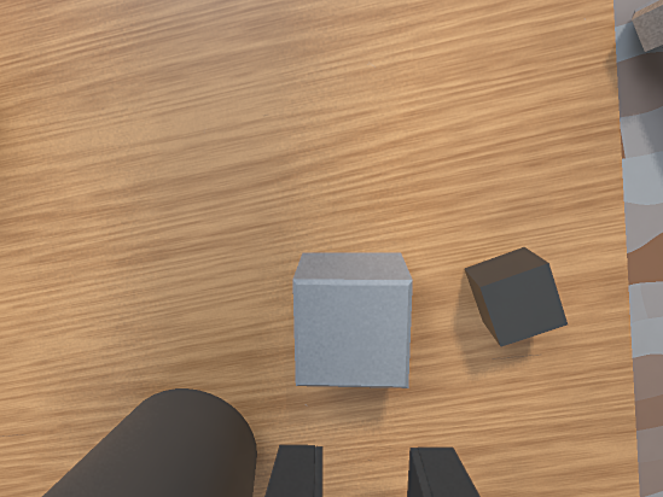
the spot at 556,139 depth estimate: 145 millimetres
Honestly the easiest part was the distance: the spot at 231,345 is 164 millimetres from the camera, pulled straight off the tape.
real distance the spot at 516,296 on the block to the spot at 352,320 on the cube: 47 millimetres
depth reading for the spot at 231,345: 164 millimetres
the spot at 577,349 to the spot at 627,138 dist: 67 millimetres
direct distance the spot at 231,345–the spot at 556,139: 120 millimetres
